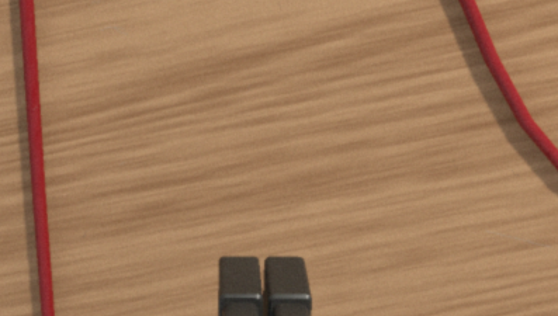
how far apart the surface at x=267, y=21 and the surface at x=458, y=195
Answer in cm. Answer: 6.9
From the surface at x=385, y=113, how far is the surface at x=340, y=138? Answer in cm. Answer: 1.3
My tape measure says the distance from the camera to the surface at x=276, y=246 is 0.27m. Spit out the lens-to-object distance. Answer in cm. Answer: 27
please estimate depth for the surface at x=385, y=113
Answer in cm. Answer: 25.9
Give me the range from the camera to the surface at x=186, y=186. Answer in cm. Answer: 26.2
